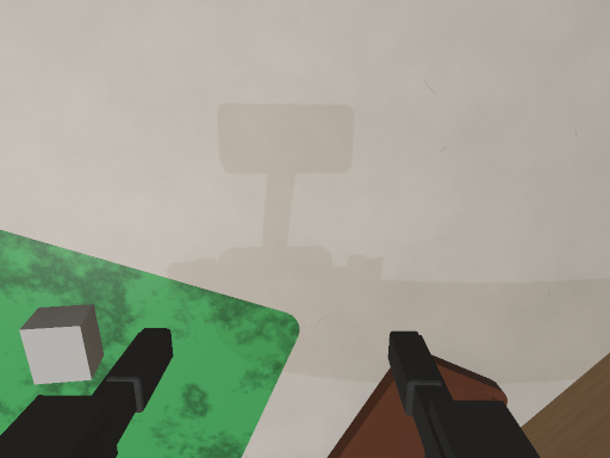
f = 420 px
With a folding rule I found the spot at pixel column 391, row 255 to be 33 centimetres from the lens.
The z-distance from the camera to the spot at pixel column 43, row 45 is 25 centimetres.
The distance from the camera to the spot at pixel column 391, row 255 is 33 centimetres.
